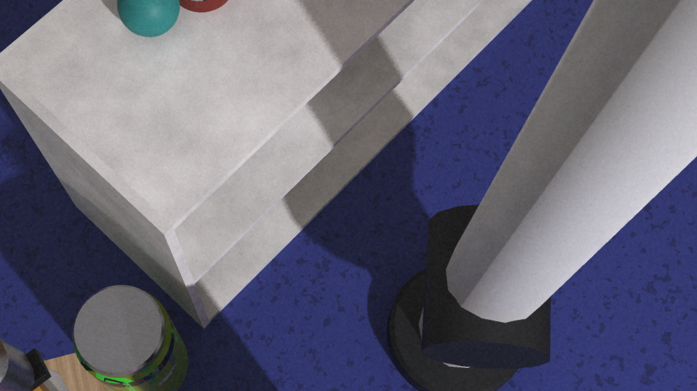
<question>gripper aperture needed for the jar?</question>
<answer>3 inches</answer>
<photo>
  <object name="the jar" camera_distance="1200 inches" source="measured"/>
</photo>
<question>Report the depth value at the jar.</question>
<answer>About 28.8 inches, going by the photo. Is 1200 inches a typo?</answer>
